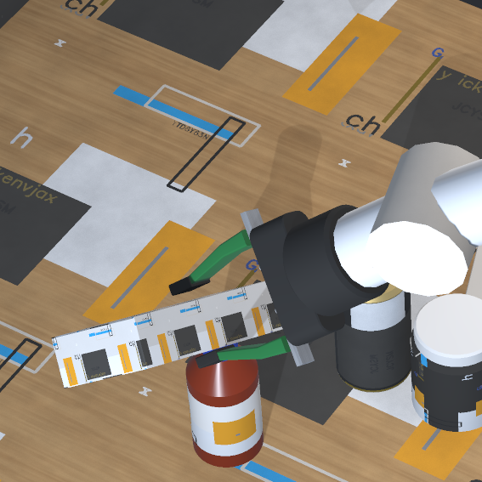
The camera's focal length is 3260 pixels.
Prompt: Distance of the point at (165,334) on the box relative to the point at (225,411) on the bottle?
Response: 0.29 meters

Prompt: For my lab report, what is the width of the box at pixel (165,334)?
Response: 0.04 meters

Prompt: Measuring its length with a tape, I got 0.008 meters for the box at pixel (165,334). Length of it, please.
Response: That 0.008 meters doesn't fit this picture. I'd estimate 0.18 meters.

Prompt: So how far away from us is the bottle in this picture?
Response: 2.69 meters

